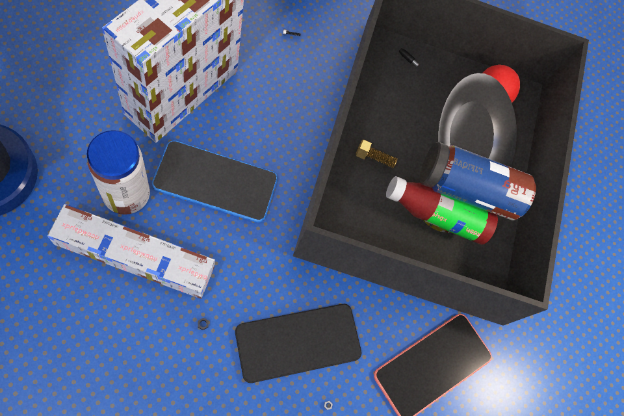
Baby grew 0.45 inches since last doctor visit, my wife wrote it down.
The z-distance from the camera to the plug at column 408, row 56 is 38 inches.
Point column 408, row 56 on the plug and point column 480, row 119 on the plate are 6 inches apart.
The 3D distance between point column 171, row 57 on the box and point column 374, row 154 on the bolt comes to 12 inches.
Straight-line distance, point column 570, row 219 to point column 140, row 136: 25 inches.
